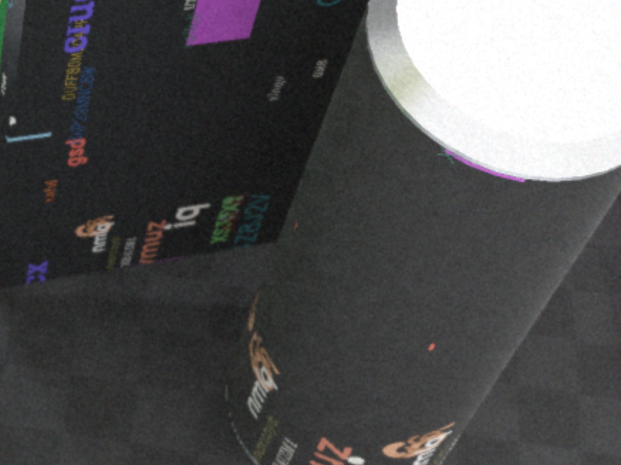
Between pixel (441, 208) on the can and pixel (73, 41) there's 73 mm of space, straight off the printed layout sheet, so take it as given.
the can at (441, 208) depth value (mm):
246
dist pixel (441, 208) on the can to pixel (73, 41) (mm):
73
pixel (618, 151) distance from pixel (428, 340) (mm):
50
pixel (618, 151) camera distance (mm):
240
